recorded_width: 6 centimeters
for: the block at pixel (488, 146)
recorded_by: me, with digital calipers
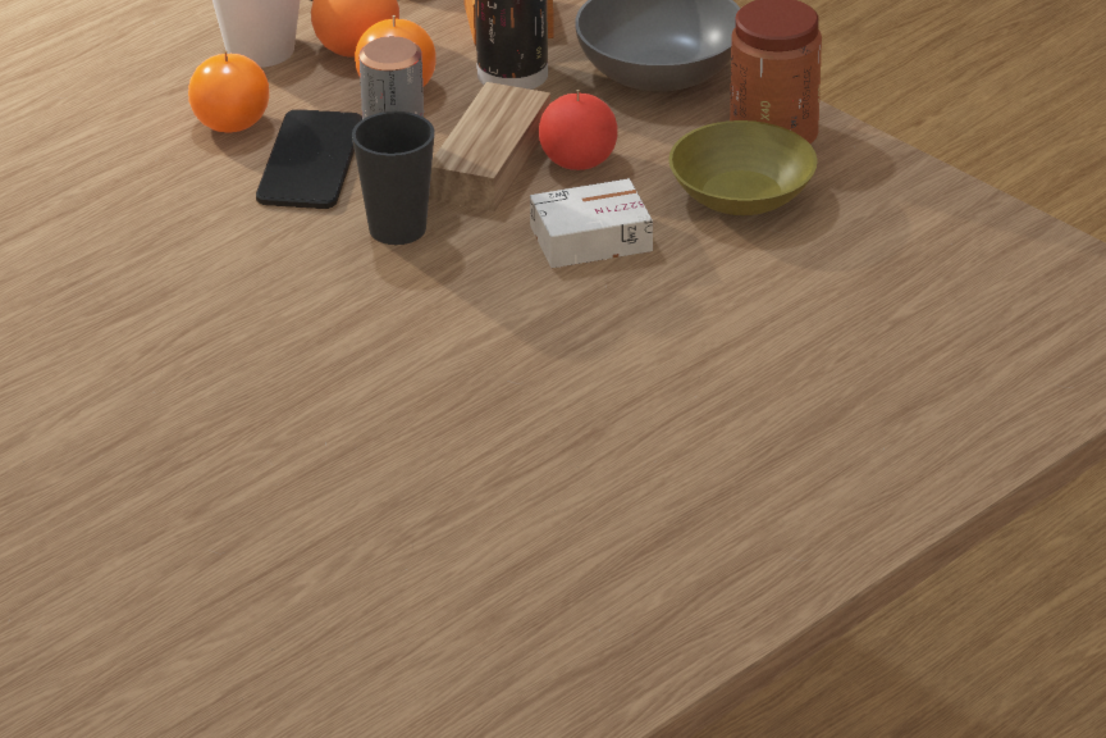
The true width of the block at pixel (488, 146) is 6 centimeters.
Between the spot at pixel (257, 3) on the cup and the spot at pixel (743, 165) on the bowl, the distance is 41 centimeters.
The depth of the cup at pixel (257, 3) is 264 centimeters.
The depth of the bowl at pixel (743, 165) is 252 centimeters.
